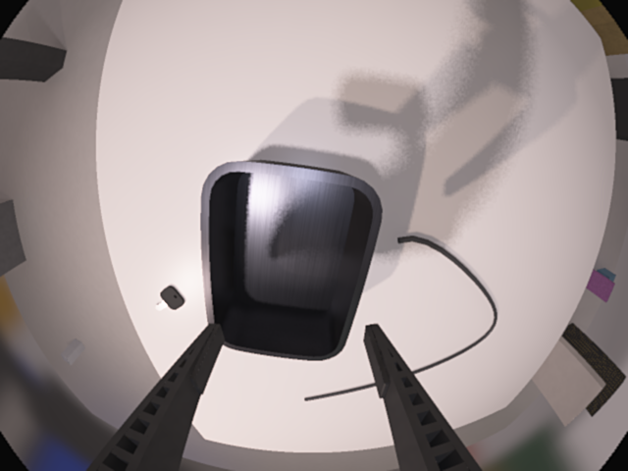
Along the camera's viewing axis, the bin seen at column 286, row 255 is 18.4 cm out.
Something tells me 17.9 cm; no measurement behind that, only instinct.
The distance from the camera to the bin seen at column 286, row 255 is 18.4 cm.
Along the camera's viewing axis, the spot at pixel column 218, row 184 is 12.1 cm out.
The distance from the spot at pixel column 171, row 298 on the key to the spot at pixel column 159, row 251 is 5.1 cm.
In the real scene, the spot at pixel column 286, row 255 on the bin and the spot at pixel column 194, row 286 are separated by 9.8 cm, point to point.
